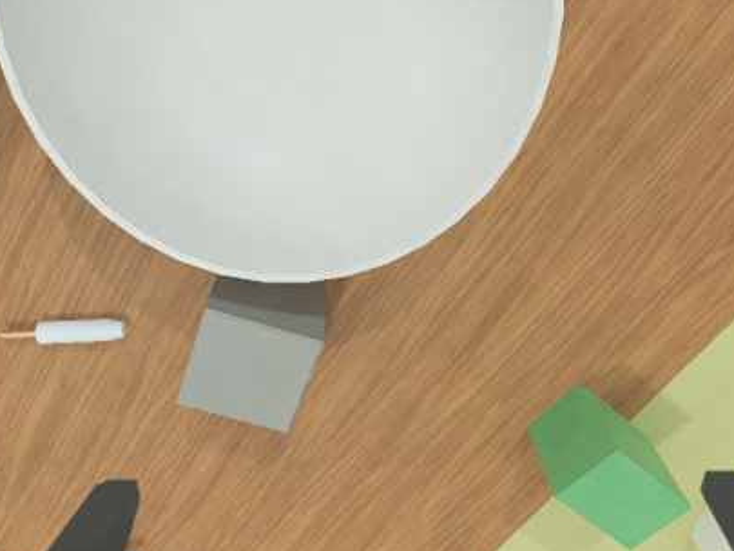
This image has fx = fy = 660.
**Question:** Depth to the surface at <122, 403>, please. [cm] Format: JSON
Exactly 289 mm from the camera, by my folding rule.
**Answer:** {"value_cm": 28.9}

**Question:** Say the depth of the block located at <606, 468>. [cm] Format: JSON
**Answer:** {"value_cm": 26}

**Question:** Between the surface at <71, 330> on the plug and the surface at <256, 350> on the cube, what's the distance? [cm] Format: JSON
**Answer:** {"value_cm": 8.7}

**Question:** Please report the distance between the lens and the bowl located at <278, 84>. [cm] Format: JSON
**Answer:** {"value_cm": 22.7}

